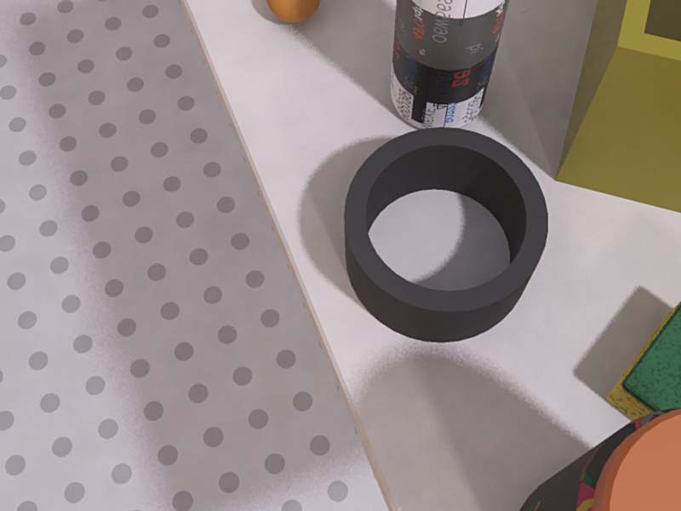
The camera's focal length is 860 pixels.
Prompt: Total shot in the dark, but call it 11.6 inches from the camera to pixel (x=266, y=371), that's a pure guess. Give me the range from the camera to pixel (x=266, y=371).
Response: approximately 42.5 inches

